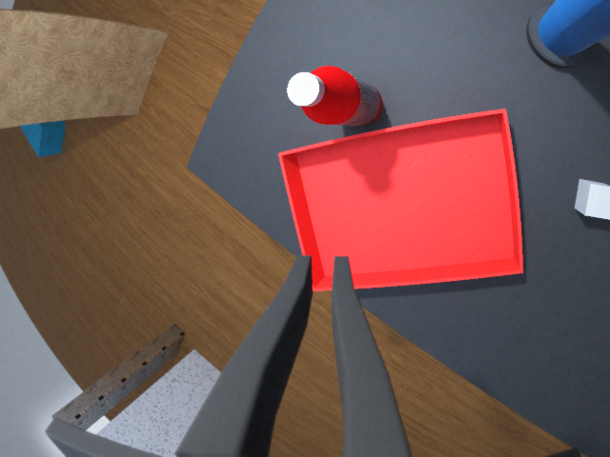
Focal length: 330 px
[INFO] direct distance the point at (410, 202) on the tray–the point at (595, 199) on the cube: 25.6 centimeters
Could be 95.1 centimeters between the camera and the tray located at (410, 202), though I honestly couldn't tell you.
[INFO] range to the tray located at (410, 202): 44.4 centimeters
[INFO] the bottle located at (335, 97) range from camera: 29.3 centimeters
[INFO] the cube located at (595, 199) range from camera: 30 centimeters
